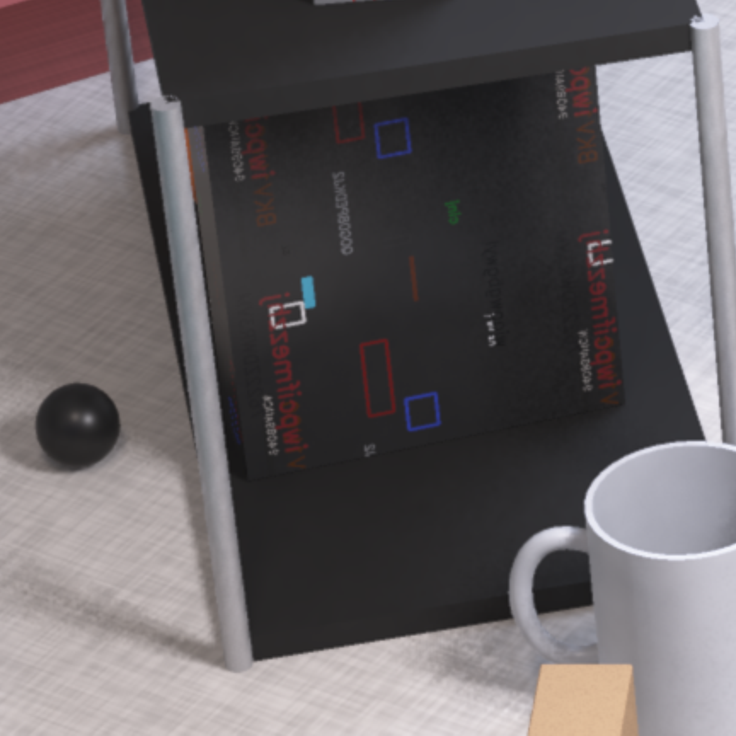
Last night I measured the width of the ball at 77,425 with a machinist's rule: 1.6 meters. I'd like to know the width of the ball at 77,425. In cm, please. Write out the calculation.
1.6 meters can't be right, so I'll go by the picture.
Depth ≈ 279.4 cm
Opposite edges: (48, 455), (107, 396)
Span in the image = √((107 − 48)² + (455 − 396)²) = 83 px
Focal length ≈ 5990 px
Physical span = depth × span in the image / focal length = 279.4 × 83 / 5990 = 3.9 cm
